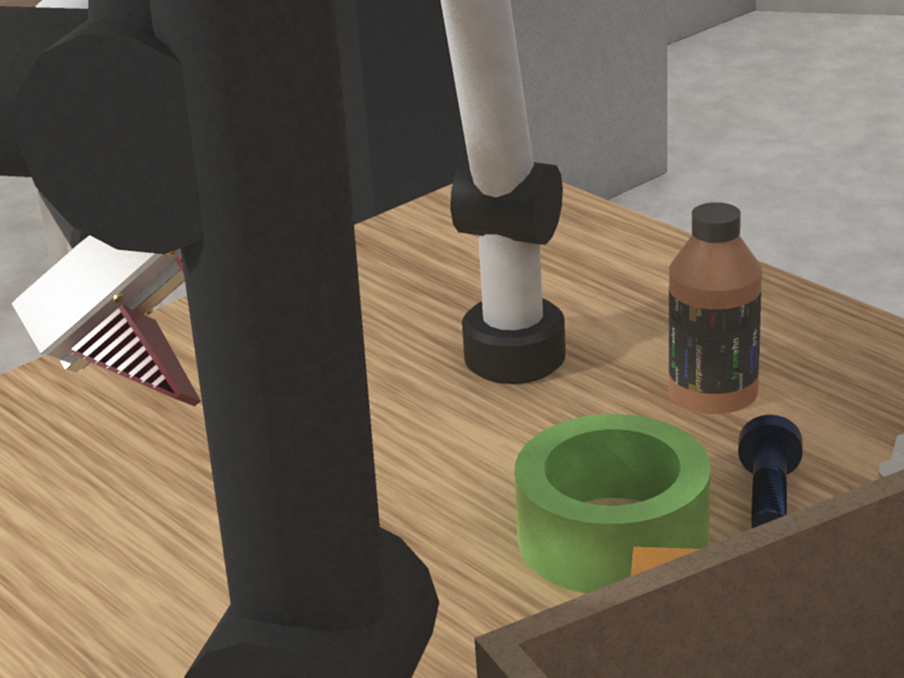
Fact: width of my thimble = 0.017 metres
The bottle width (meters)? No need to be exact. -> 0.06
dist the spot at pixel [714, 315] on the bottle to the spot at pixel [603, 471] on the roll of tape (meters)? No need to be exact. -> 0.13
